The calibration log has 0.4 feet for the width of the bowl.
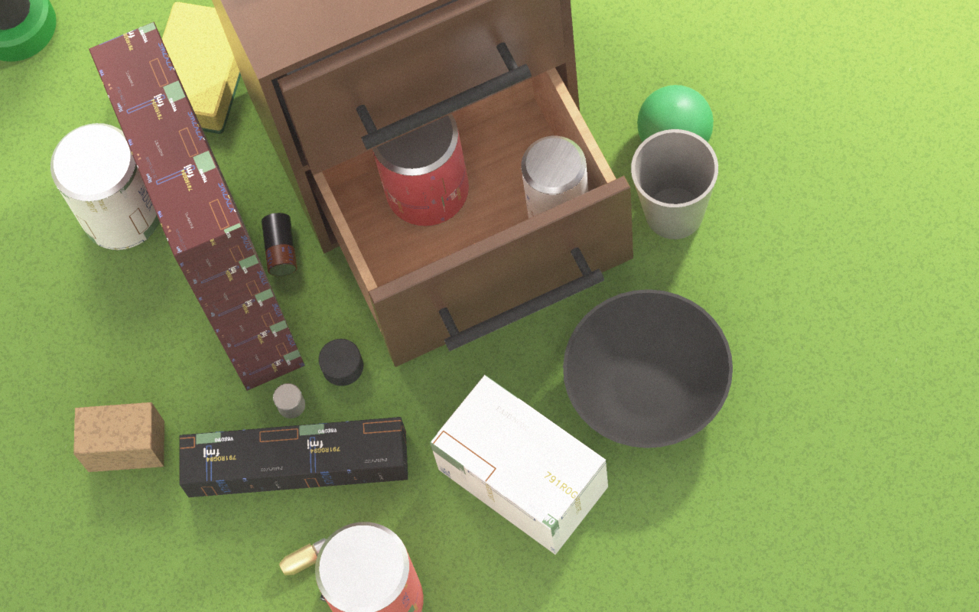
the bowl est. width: 0.4 feet
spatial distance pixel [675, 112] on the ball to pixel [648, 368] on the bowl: 0.6 feet
